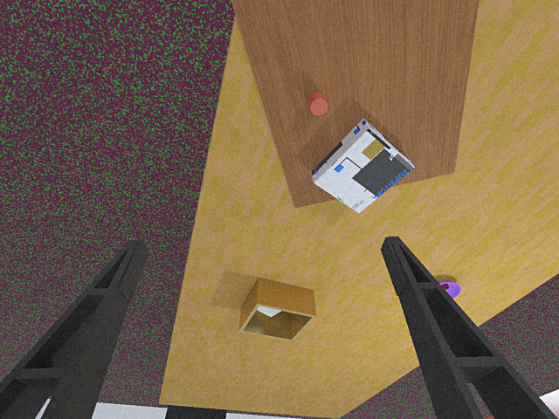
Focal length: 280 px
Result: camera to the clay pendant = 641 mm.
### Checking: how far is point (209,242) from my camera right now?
The depth is 520 mm.

